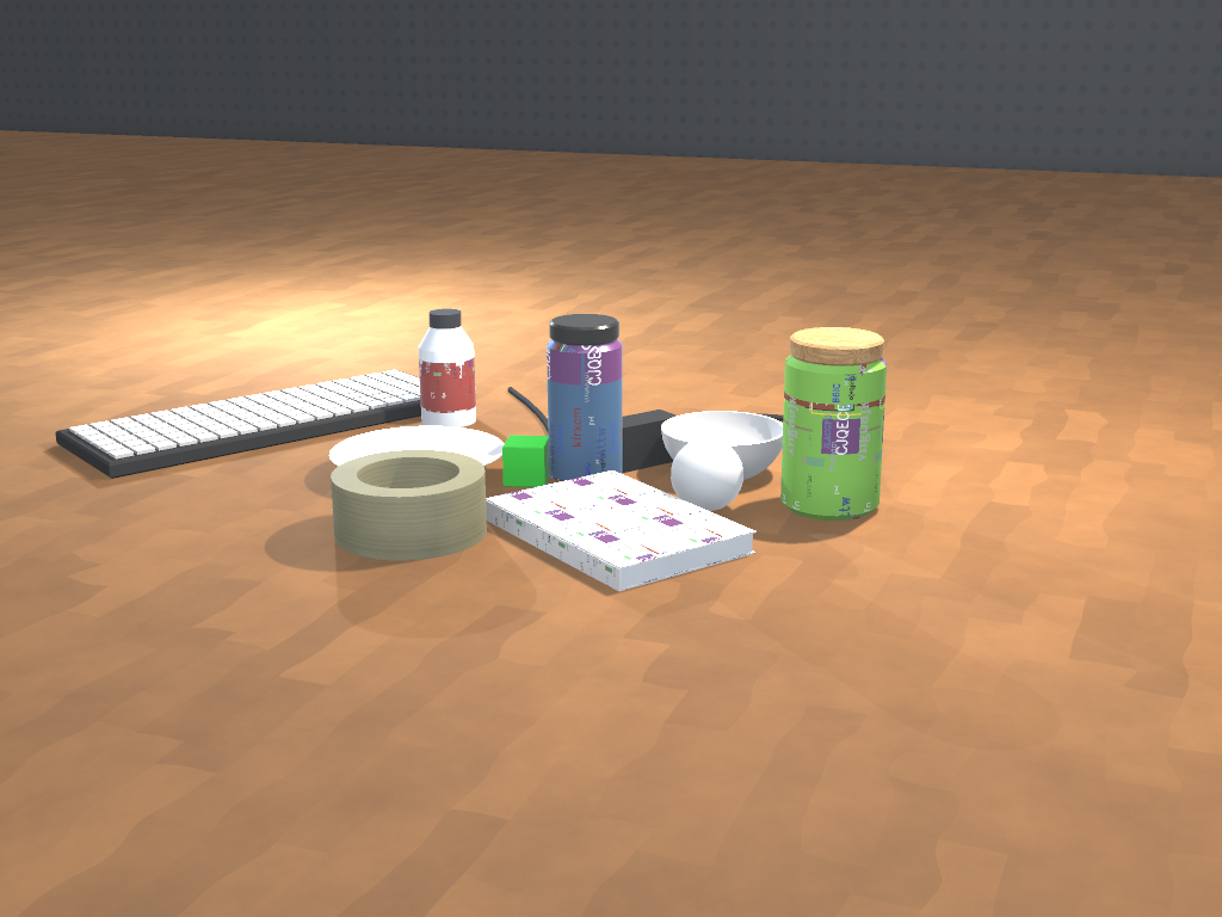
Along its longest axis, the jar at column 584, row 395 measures 13 centimeters.
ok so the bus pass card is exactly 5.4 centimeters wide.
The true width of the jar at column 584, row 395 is 6 centimeters.
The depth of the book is 105 centimeters.
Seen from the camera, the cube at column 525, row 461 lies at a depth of 118 centimeters.
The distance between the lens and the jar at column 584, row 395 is 116 centimeters.
